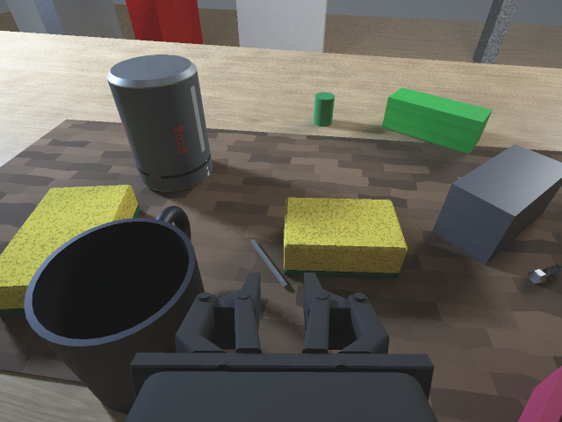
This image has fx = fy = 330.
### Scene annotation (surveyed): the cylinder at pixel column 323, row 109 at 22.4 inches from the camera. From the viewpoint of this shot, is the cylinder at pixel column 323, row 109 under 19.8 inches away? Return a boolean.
false

